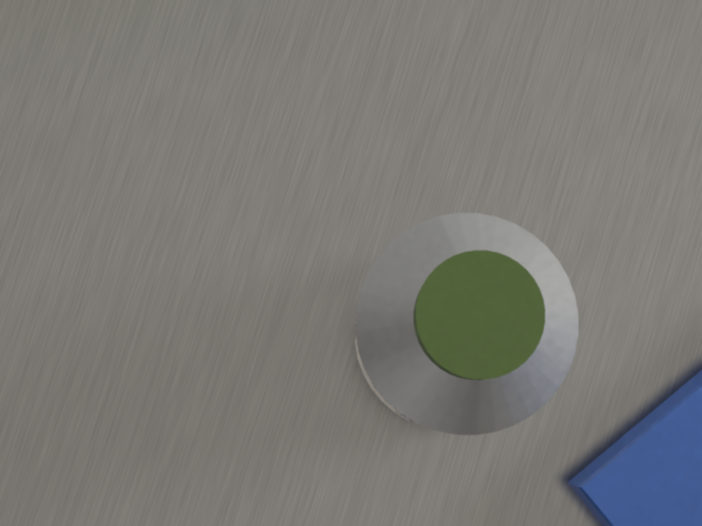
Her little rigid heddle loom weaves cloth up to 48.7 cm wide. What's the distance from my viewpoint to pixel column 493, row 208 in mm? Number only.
464
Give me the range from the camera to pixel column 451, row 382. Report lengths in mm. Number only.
351
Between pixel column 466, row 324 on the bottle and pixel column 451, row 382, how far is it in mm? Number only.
23
